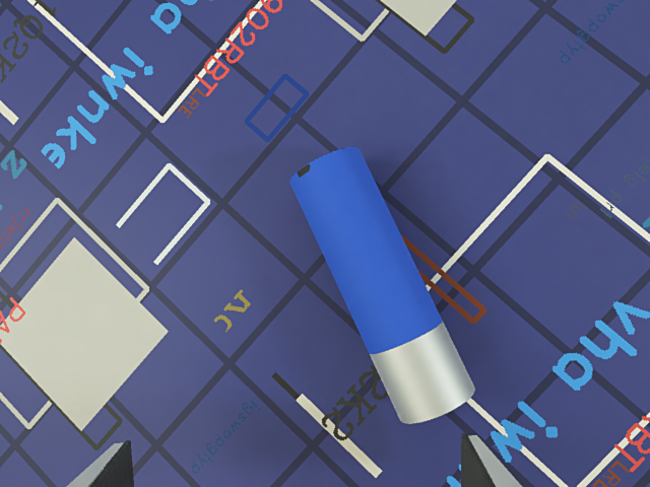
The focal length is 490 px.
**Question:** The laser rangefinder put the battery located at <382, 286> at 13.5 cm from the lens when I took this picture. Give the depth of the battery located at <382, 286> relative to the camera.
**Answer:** 13.5 cm.

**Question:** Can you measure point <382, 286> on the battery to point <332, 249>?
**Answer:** 1.8 cm.

